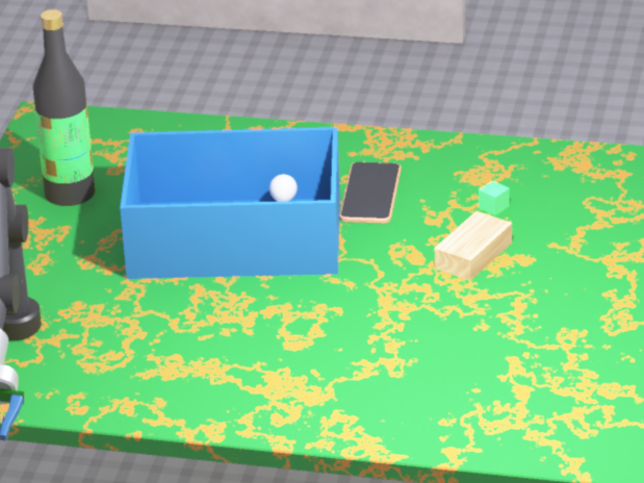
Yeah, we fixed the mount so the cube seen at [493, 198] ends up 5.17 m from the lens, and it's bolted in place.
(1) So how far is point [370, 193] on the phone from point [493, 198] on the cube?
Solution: ~0.23 m.
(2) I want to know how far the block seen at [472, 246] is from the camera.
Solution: ~5.04 m.
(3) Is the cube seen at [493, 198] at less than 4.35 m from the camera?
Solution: No.
